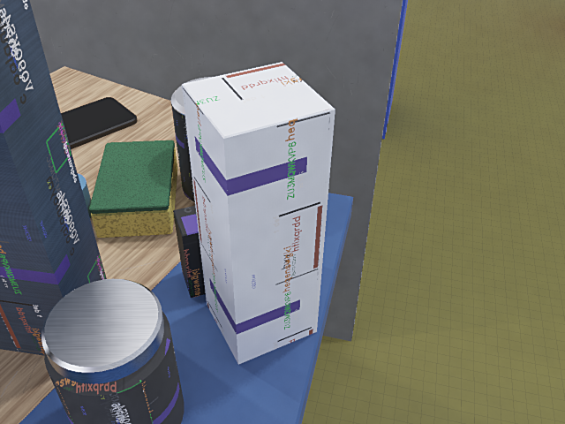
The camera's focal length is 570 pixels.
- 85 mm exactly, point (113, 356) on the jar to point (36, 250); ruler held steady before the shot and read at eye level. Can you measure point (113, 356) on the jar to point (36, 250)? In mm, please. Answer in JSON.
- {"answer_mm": 85}
